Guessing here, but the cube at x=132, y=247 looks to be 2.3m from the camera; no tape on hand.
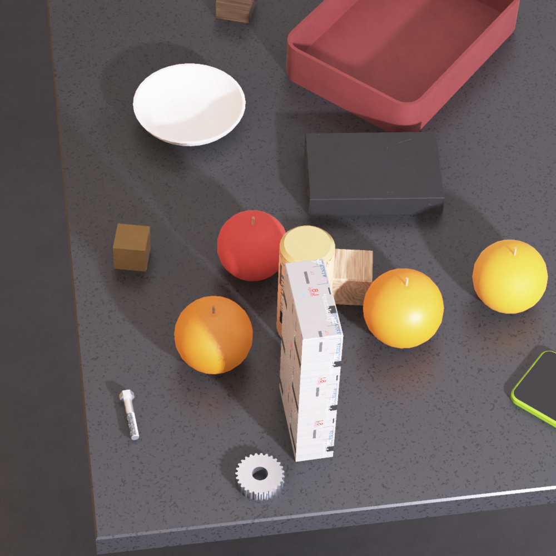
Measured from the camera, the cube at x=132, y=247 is 1.8m away.
